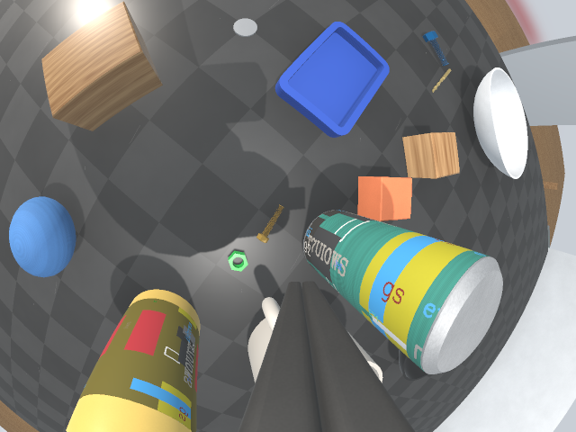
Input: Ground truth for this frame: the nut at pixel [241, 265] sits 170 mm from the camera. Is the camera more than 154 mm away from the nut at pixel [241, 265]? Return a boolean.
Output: true
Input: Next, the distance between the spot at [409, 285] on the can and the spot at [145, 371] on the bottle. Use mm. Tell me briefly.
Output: Straight line: 121 mm.
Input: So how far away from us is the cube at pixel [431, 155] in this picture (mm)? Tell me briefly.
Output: 166 mm from the camera.
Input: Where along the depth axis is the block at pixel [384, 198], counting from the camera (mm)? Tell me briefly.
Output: The camera is 161 mm from the block at pixel [384, 198].
